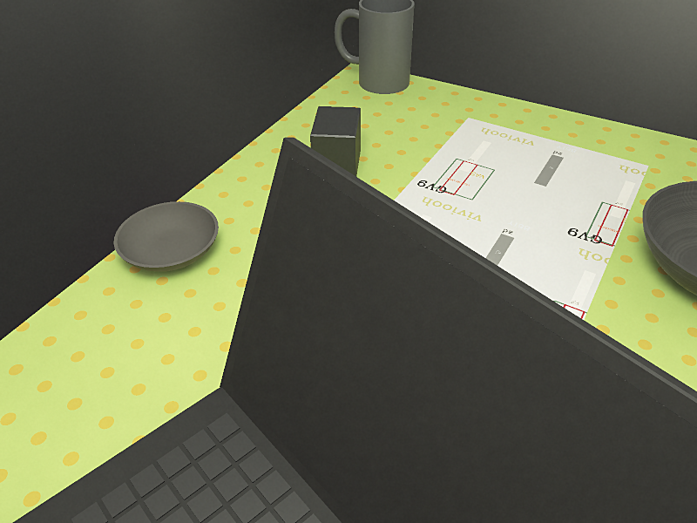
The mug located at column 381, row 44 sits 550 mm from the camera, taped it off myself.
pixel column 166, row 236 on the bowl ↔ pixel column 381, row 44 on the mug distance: 272 mm
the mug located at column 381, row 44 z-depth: 550 mm
